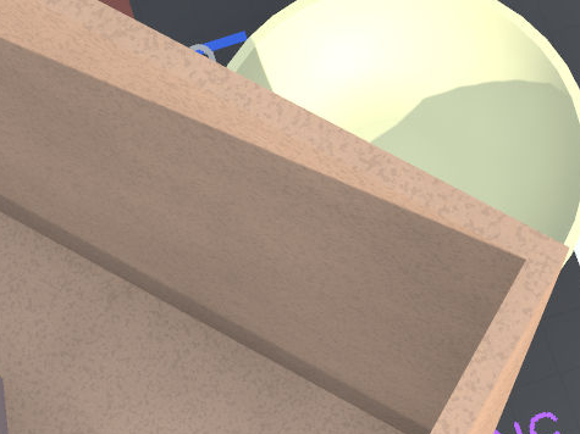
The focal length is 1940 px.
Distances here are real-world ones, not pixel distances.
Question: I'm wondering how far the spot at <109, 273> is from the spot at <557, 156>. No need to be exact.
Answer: 13 cm

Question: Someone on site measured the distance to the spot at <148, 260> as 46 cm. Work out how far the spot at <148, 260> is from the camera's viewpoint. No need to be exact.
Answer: 46 cm

